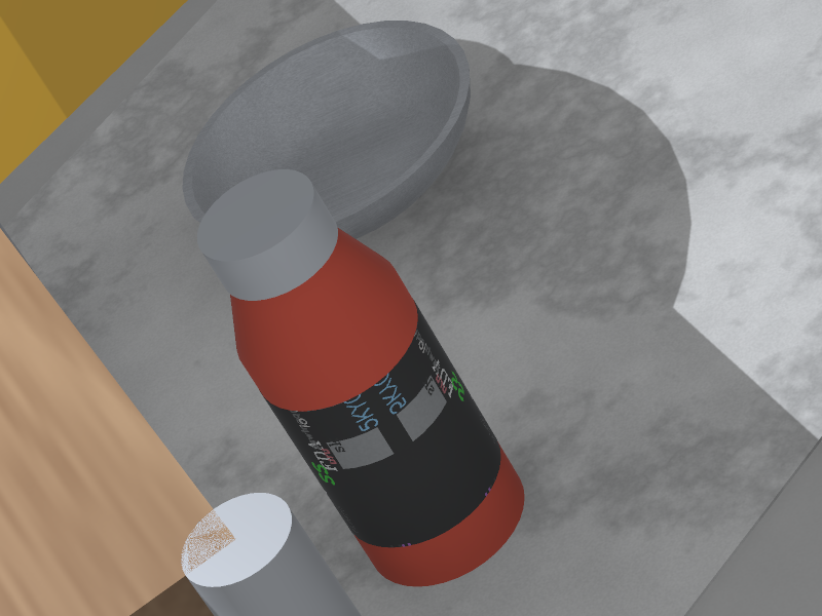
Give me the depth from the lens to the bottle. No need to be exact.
76 centimeters.

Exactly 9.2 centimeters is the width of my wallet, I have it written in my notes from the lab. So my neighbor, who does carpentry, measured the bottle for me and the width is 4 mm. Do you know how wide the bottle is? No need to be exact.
About 4 centimeters, going by the photo. Is 4 mm a typo?

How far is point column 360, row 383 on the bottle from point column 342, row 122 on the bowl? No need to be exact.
21 centimeters.

